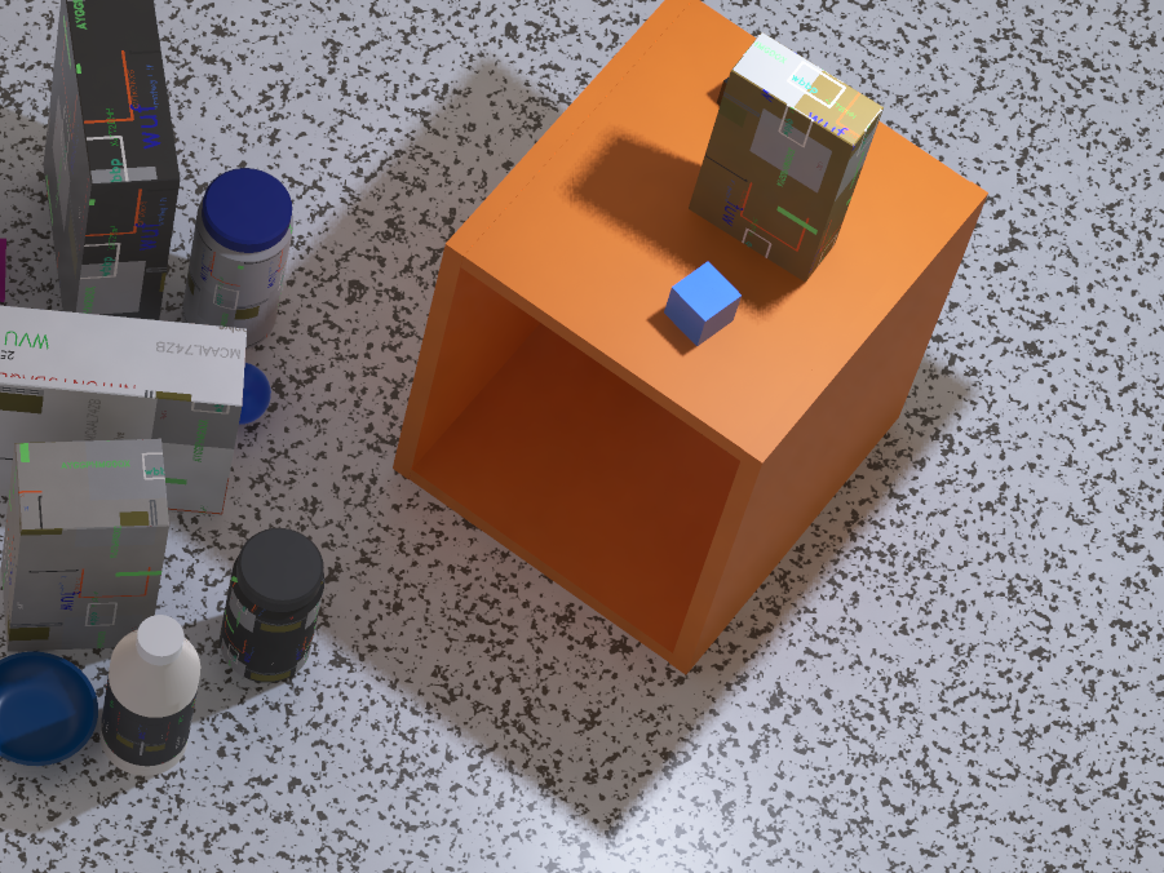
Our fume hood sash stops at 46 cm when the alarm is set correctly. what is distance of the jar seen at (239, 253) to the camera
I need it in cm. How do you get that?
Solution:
Real span: about 6.4 cm
Opposite edges: (191, 248), (285, 265)
Span in pixels = sqrt((285 - 191)^2 + (265 - 248)^2) = 96 px
Focal length: about 5360 px
Distance from the camera = focal length * real span / span in pixels = 5360 * 6.4 / 96 = 357.3 cm
